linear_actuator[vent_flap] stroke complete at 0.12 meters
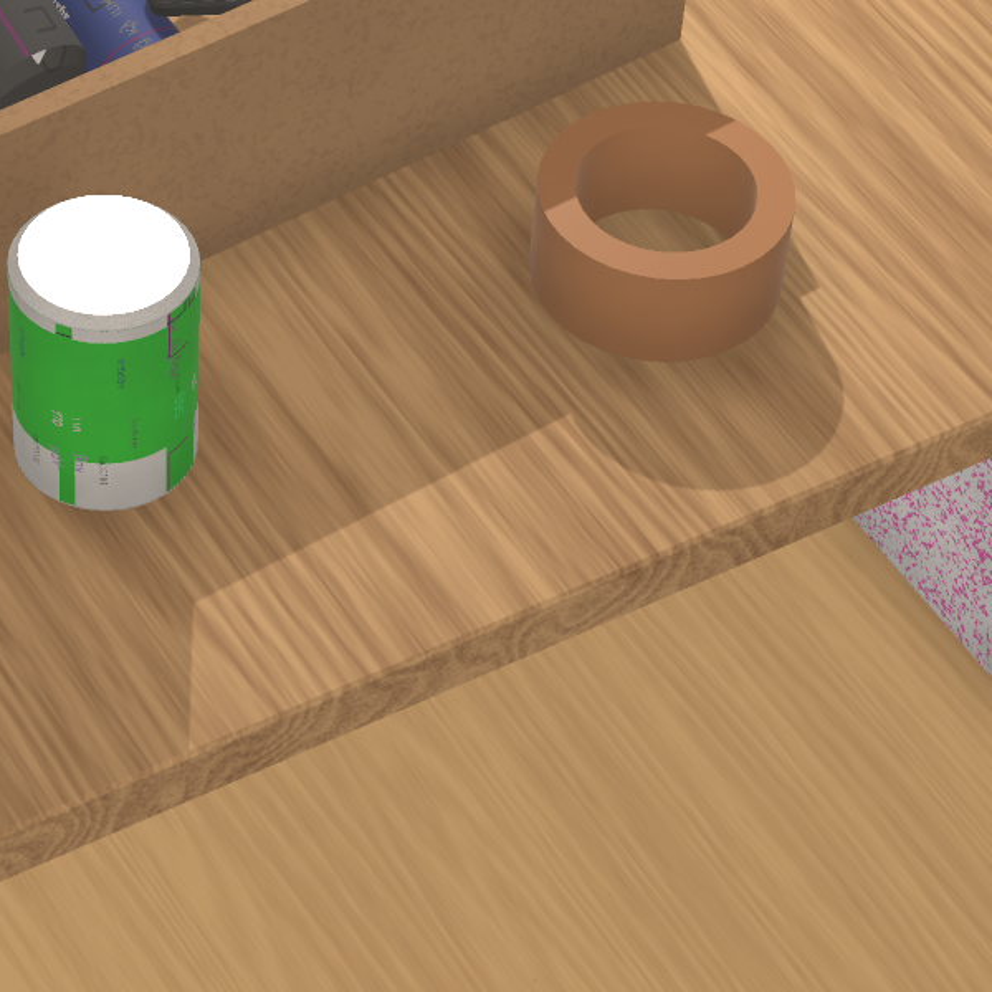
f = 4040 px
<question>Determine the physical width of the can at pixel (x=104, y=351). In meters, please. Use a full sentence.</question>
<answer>The can at pixel (x=104, y=351) has a width of 0.07 meters.</answer>
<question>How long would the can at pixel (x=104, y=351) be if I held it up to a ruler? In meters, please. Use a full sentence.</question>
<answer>The overall length of the can at pixel (x=104, y=351) works out to 0.13 meters.</answer>
